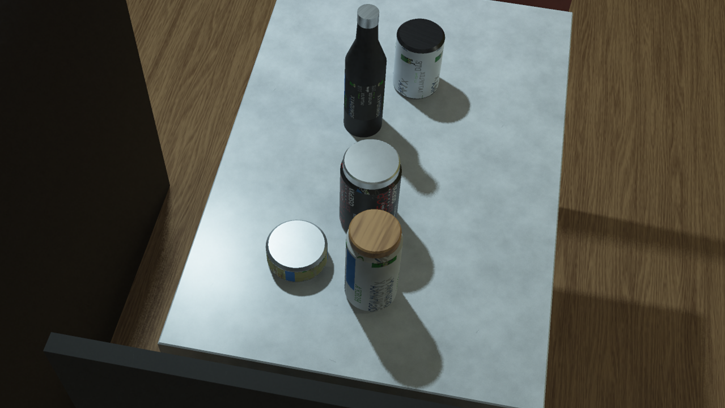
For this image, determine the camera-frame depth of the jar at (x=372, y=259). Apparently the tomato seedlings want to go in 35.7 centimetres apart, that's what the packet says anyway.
Roughly 112.4 centimetres.
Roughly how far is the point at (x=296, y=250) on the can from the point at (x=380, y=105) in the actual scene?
Close to 27 centimetres.
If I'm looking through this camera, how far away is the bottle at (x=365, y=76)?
129.5 centimetres or so.
